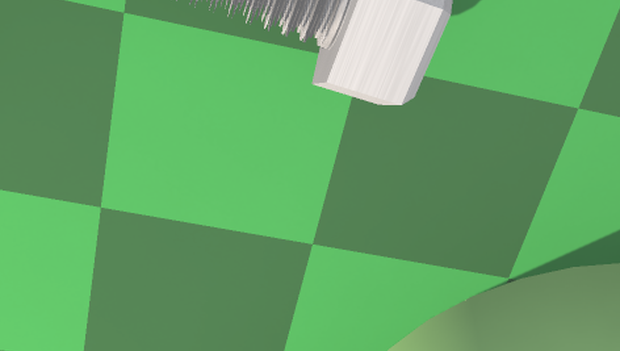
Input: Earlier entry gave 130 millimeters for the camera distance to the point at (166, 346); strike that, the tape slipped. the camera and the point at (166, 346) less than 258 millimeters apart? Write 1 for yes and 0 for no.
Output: 1
